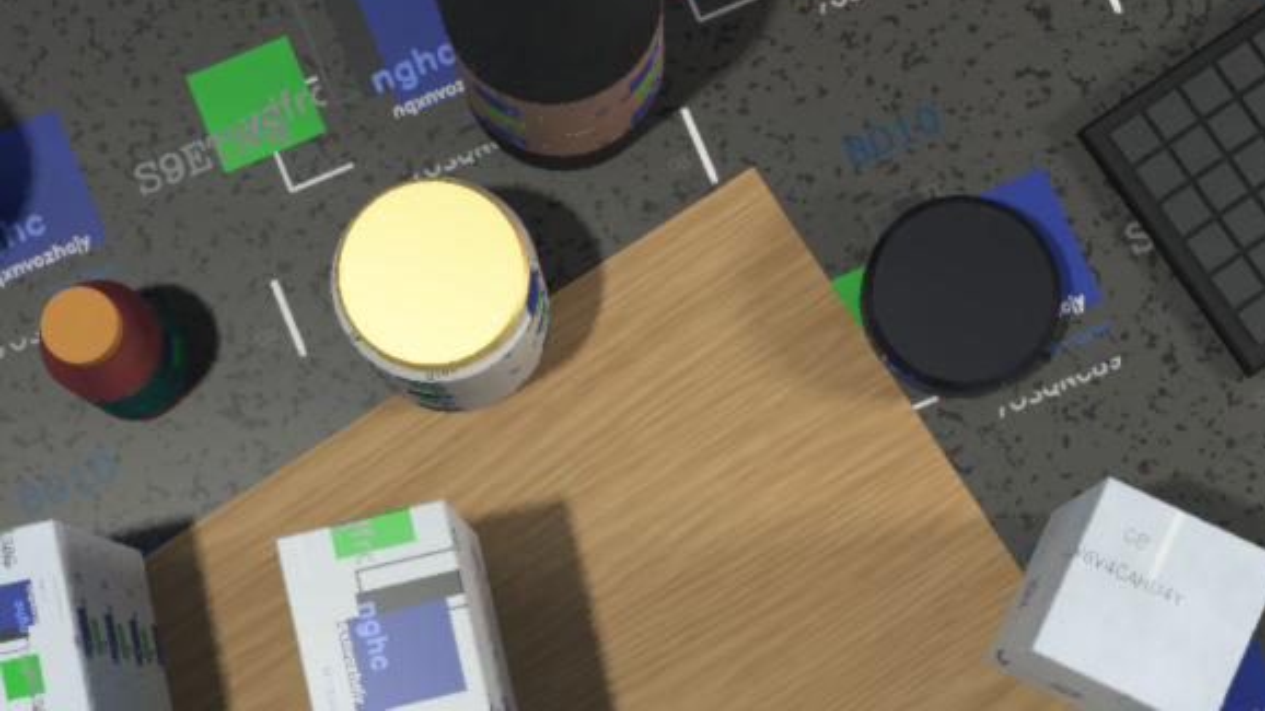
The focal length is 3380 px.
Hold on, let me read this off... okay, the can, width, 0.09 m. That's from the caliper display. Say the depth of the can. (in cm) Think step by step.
True size ≈ 9.0 cm (your figure)
Edge pixels: (861, 296), (1060, 296)
Size in pixels = 1060 - 861 = 199 px
Distance = focal length · true size / size in pixels = 3380 · 9.0 / 199 = 152.9 cm
